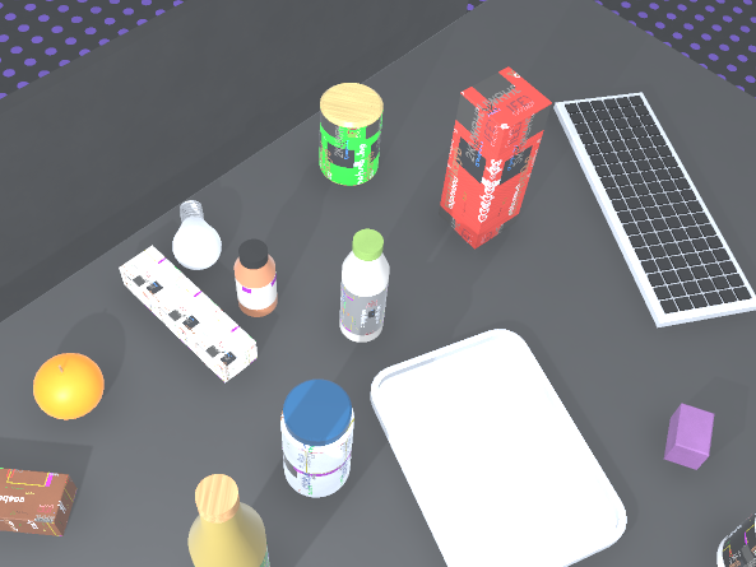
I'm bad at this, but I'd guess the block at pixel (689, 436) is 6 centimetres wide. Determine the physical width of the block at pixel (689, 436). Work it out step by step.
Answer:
Distance ≈ 89.4 cm
Edges: (669, 433), (710, 440)
Apparent size = sqrt((710 - 669)^2 + (440 - 433)^2) = 42 px
Focal length ≈ 880 px
True size = distance * apparent size / focal length = 89.4 * 42 / 880 = 4.3 cm
